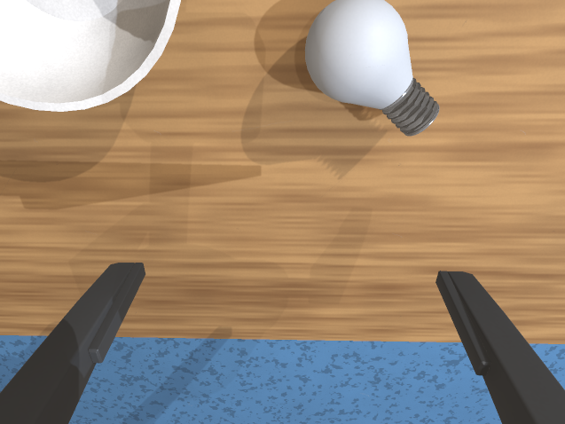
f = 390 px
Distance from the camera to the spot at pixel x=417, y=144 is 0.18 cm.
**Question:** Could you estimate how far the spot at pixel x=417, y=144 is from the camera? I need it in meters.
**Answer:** That 0.18 cm doesn't fit this picture. I'd estimate 0.18 m.

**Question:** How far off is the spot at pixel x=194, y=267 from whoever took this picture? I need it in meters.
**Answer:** 0.225 m

